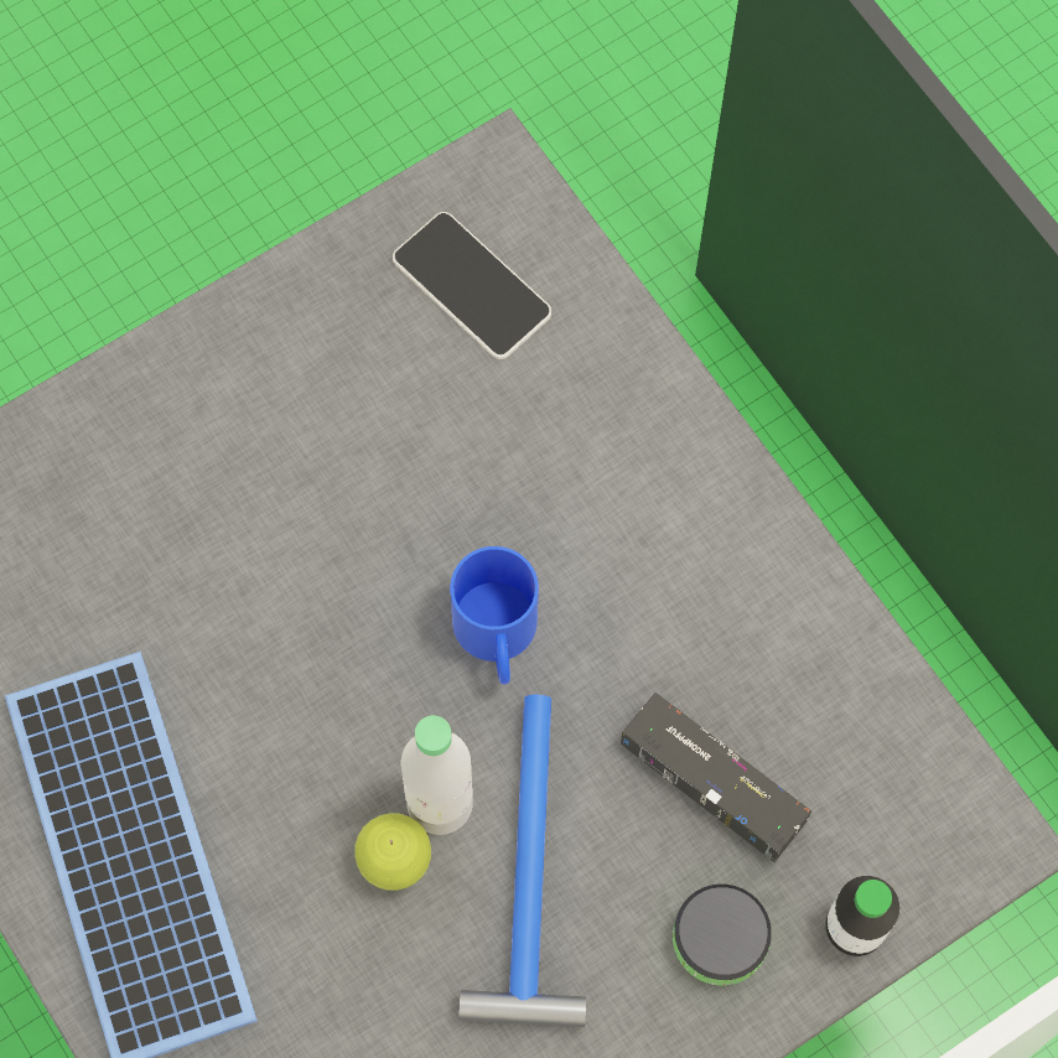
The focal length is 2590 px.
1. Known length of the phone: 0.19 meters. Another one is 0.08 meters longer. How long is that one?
0.27 meters.
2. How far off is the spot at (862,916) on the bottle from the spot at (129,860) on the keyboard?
0.8 meters.
